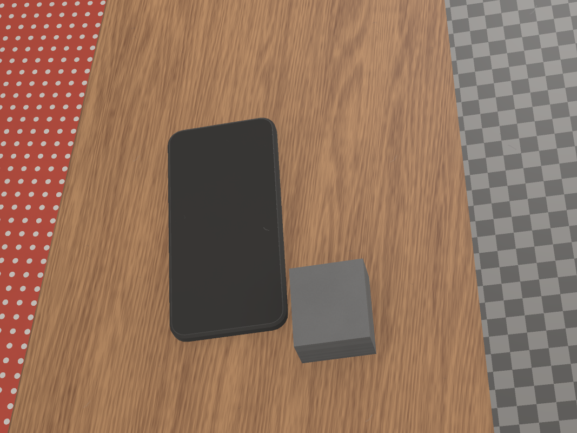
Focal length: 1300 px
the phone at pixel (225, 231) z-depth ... 79 centimeters
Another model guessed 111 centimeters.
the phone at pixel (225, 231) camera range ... 79 centimeters
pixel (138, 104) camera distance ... 86 centimeters
